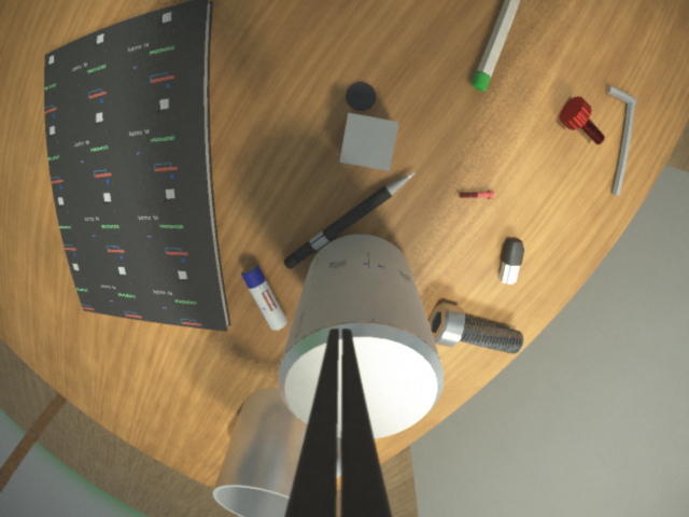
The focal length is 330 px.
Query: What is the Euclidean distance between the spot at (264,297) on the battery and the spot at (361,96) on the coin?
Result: Roughly 0.15 m.
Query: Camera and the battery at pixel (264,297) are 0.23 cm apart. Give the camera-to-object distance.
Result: It looks closer to 0.225 m, so I'd double-check that 0.23 cm.
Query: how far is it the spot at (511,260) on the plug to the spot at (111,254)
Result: Roughly 0.31 m.
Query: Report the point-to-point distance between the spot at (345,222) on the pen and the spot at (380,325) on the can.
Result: Roughly 0.1 m.
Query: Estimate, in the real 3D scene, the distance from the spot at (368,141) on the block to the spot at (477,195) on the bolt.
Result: Roughly 0.084 m.
